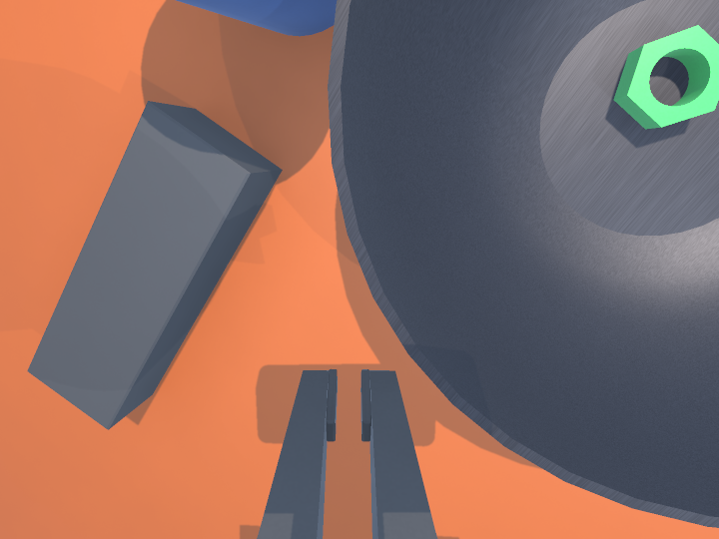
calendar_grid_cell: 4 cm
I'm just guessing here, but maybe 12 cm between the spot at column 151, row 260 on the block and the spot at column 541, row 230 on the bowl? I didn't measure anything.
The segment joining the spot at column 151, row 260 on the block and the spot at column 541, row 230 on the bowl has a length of 15 cm.
